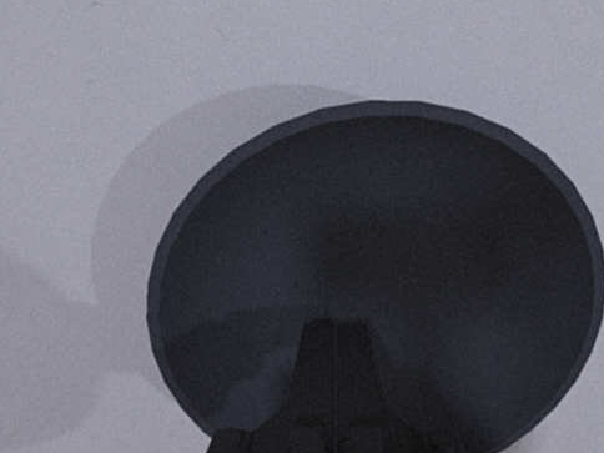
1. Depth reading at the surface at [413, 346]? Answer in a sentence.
The camera sees the surface at [413, 346] at a depth of 13 cm.
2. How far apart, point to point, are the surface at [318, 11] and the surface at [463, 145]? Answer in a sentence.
The segment joining the surface at [318, 11] and the surface at [463, 145] has a length of 4.6 cm.
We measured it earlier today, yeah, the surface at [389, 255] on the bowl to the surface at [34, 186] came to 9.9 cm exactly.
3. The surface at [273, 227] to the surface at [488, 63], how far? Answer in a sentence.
In the real scene, the surface at [273, 227] and the surface at [488, 63] are separated by 6.9 cm, point to point.
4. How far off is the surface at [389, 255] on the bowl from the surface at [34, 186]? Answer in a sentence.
Measured point to point, the surface at [389, 255] on the bowl and the surface at [34, 186] are 9.9 cm apart.
